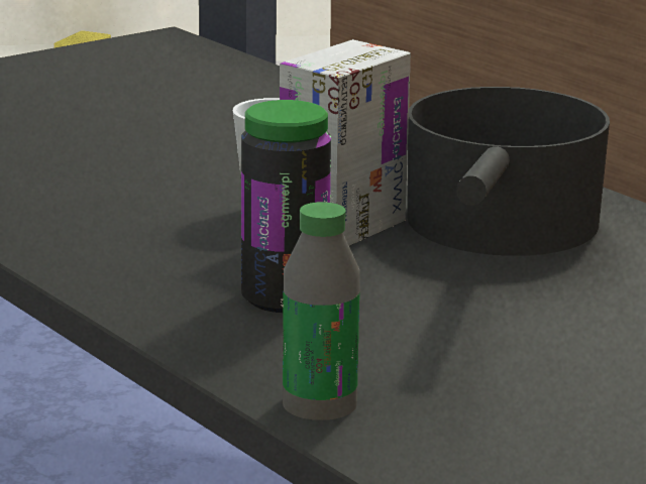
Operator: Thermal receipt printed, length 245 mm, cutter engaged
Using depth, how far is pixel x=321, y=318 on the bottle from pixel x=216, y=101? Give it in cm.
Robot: 73.3
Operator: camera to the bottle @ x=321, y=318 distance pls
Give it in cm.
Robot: 121.8
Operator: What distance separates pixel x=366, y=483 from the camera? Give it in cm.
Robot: 116.5
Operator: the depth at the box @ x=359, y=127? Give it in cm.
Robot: 151.2
